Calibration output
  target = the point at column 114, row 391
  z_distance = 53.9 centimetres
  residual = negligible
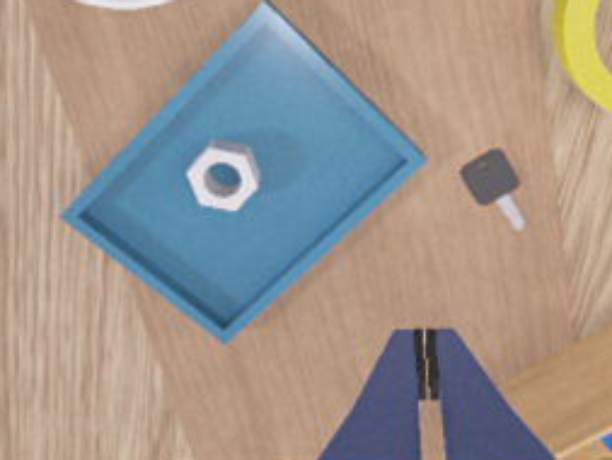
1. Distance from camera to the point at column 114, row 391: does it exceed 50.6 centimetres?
Yes.
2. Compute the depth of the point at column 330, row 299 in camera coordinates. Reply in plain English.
The camera is 49.8 centimetres from the point at column 330, row 299.
